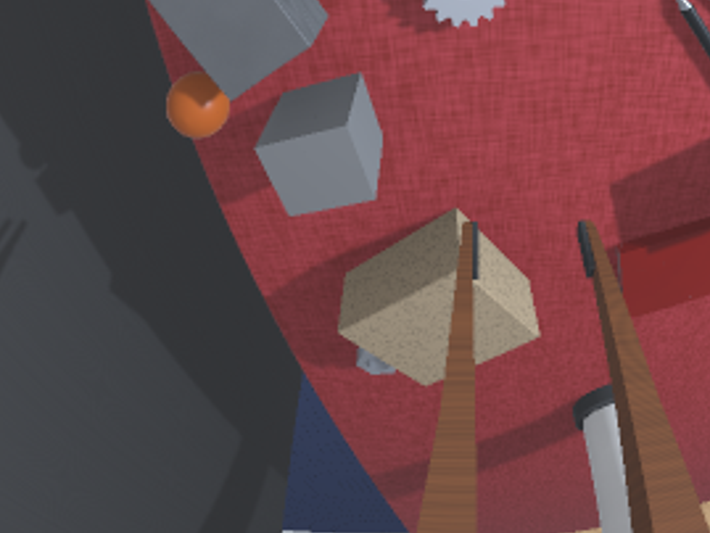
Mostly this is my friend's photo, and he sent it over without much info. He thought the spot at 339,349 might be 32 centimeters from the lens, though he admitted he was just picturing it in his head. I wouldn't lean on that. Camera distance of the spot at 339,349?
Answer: 42.4 centimeters.
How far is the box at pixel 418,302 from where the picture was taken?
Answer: 28.5 centimeters.
